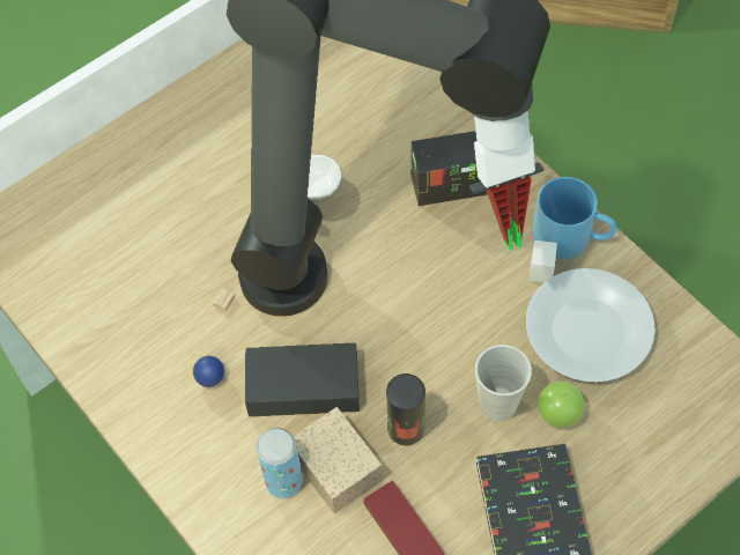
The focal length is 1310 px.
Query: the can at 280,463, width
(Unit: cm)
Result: roughly 5 centimeters
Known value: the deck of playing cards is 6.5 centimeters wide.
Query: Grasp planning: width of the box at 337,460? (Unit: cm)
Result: My estimate is 9 centimeters.
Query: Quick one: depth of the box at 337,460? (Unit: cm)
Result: About 179 centimeters from the camera.
